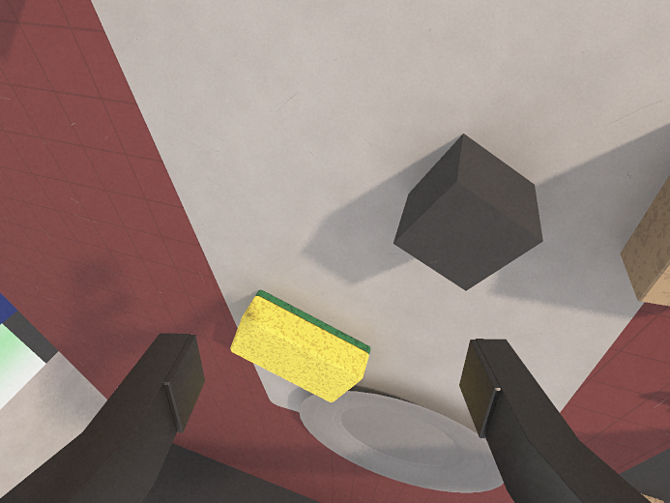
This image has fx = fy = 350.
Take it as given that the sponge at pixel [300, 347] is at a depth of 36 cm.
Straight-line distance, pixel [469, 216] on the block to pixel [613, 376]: 24 cm.
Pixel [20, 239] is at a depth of 49 cm.
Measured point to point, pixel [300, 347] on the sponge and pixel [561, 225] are 25 cm apart.
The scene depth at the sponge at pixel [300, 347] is 36 cm.
